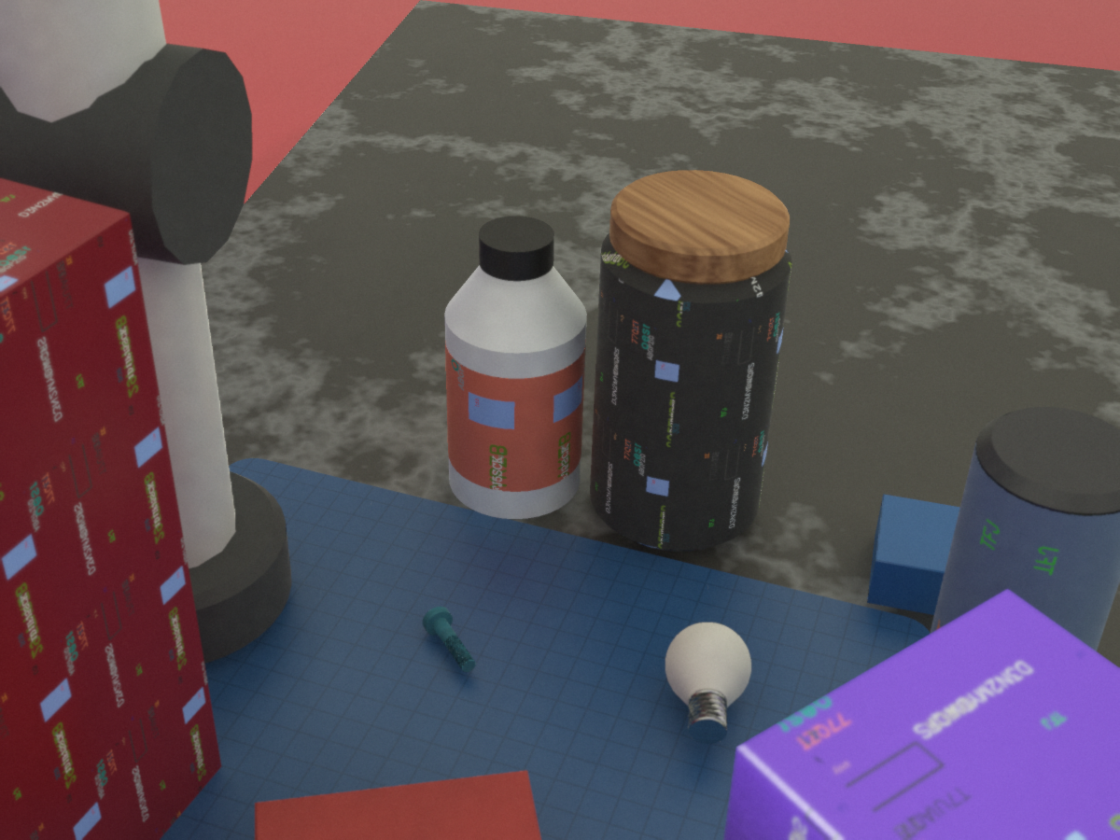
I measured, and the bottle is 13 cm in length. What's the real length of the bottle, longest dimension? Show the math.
True span ≈ 13.0 cm (given)
No estimate is needed, so the answer is 13.0 cm.
